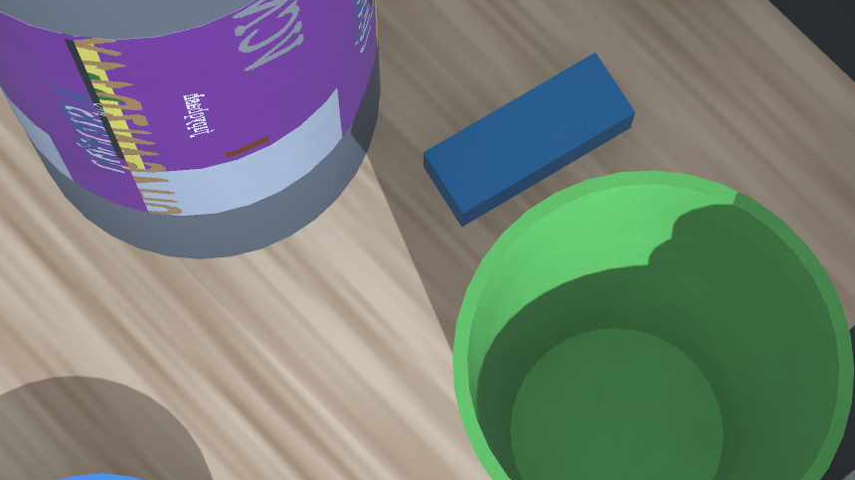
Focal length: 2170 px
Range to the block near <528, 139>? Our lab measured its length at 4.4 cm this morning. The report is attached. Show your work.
True size = 4.4 cm (given)
Edges: (439, 191), (618, 86)
Size in the image = sqrt((618 - 439)^2 + (191 - 86)^2) = 208 px
Depth = focal length * true size / size in the image = 2170 * 4.4 / 208 = 45.9 cm
